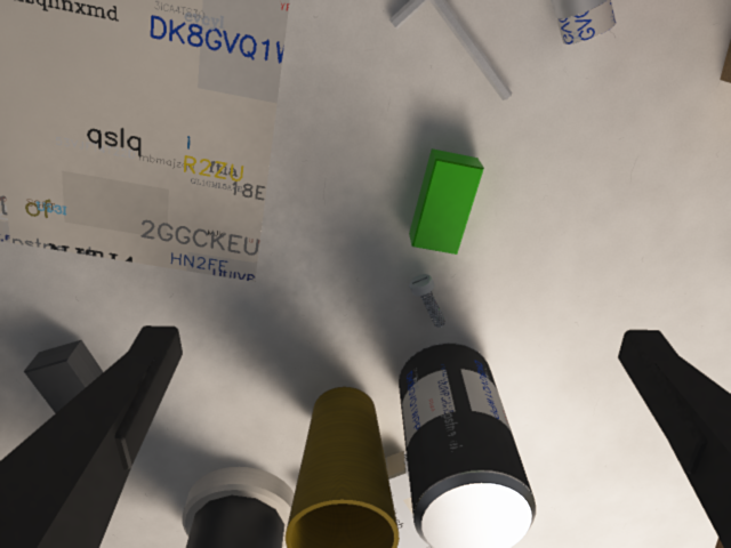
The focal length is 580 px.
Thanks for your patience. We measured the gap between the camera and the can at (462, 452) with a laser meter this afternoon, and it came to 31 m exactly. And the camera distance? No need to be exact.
31 m can't be right. It looks like about 31 centimetres.

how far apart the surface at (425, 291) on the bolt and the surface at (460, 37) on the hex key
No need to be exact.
approx 15 centimetres

